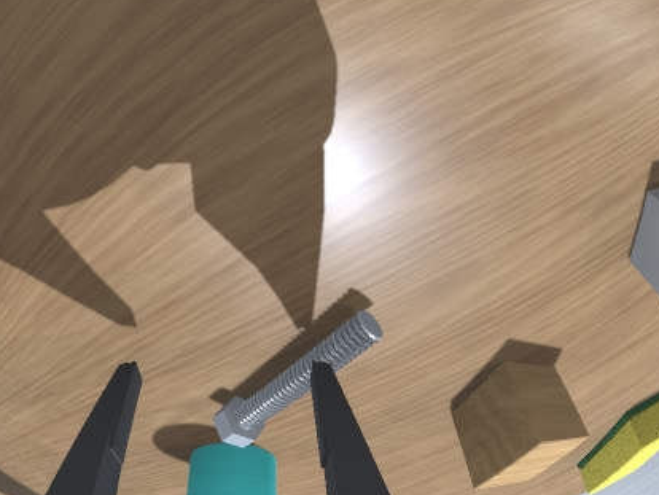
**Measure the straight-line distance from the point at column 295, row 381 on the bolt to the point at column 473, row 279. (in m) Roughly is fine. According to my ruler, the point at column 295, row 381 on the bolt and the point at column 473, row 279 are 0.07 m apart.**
0.07 m

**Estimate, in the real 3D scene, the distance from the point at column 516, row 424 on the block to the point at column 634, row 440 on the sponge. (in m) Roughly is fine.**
0.26 m

